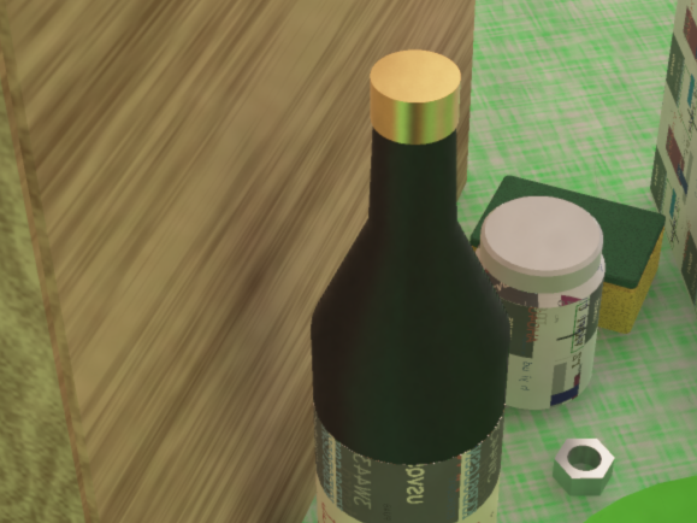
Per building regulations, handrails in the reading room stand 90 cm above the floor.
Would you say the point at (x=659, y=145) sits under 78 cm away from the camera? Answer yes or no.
No.
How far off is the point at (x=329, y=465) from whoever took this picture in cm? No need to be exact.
64
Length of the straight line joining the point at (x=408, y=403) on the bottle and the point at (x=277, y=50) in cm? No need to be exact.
14
